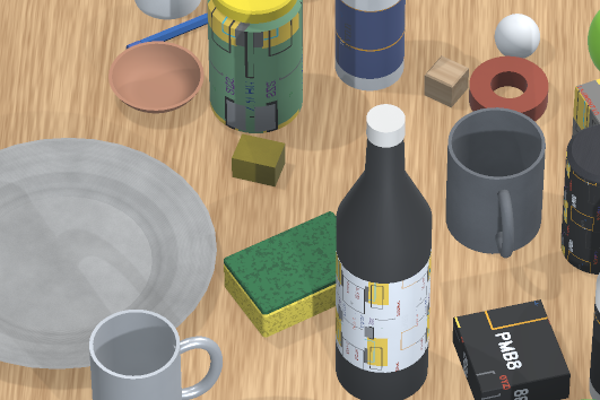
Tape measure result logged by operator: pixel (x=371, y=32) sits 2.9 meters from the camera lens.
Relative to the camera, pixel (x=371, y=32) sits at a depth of 2.9 meters.
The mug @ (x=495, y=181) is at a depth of 2.8 meters.
